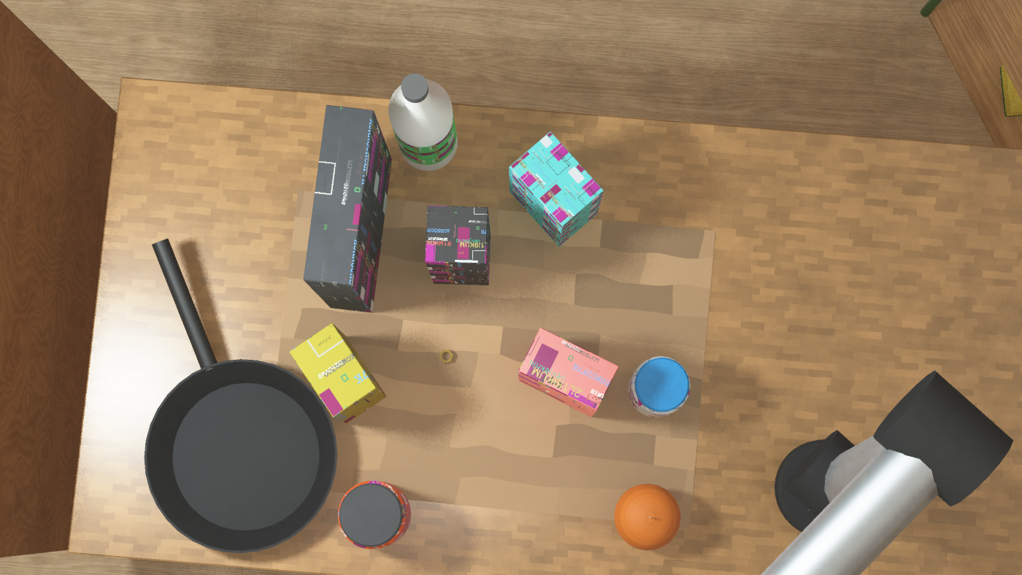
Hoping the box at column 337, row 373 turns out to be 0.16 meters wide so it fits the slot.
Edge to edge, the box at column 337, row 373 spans 0.07 meters.
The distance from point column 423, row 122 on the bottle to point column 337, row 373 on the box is 0.31 meters.
